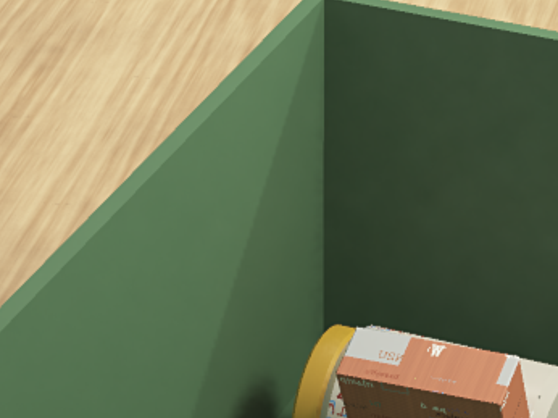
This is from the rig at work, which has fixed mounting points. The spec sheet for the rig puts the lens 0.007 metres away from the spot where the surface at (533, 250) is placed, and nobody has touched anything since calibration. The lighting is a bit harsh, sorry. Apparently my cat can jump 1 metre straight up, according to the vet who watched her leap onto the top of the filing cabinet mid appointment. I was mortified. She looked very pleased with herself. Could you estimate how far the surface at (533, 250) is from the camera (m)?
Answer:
Roughly 1.5 metres. The 0.007 metres figure must have the wrong number or unit.
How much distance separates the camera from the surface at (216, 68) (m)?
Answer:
1.9 metres
